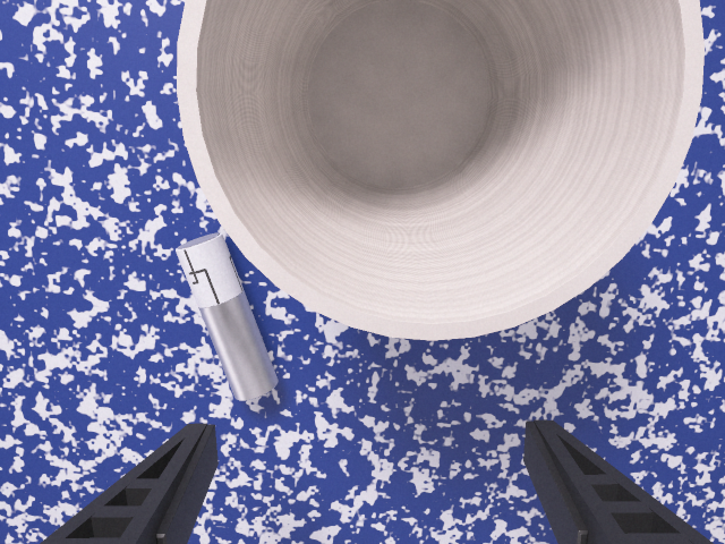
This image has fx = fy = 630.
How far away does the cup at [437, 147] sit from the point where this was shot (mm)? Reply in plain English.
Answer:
I'd say 184 mm.
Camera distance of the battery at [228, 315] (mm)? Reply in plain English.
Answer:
185 mm.
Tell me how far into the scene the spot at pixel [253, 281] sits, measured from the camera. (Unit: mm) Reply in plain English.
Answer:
The camera is 197 mm from the spot at pixel [253, 281].
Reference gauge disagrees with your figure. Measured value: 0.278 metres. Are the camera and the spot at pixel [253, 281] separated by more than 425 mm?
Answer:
nope
